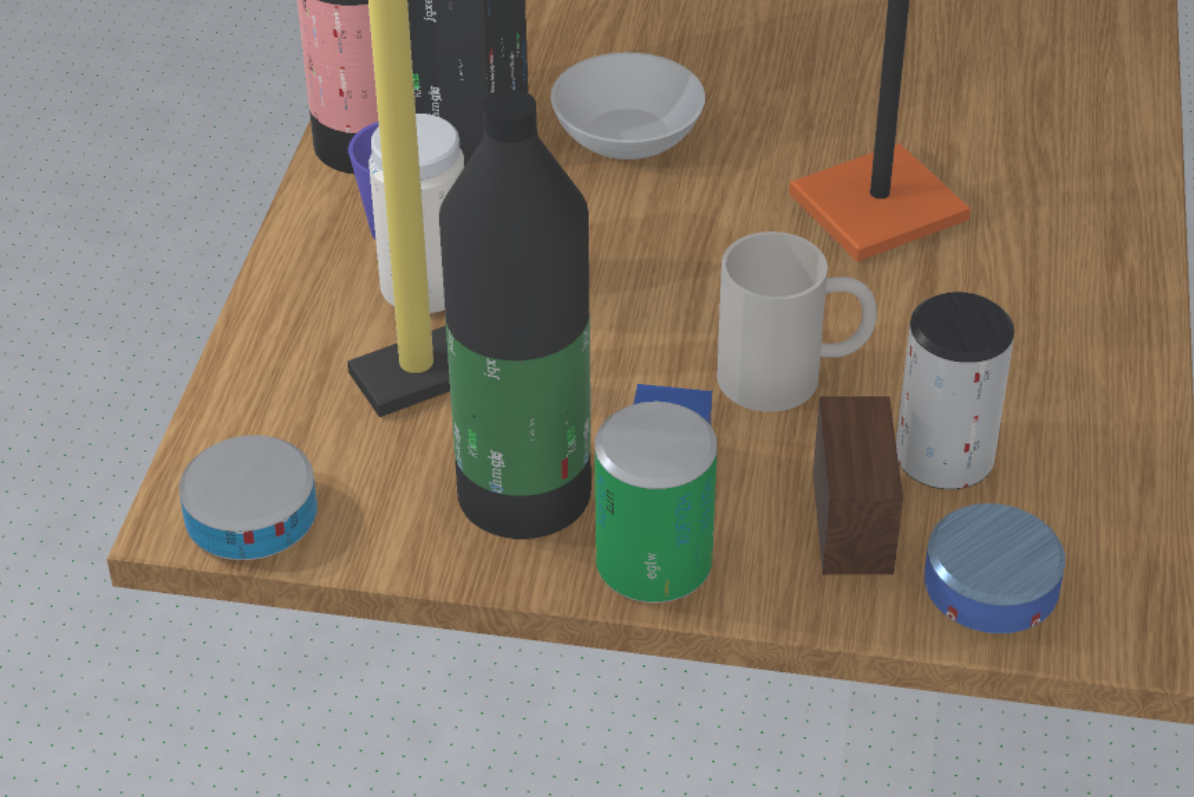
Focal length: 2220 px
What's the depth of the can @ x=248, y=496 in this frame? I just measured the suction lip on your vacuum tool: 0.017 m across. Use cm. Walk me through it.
True size ≈ 8.3 cm
Opposite edges: (182, 507), (314, 488)
Size in pixels = sqrt((314 - 182)^2 + (507 - 488)^2) = 133 px
Depth = focal length * true size / size in pixels = 2220 * 8.3 / 133 = 138.5 cm
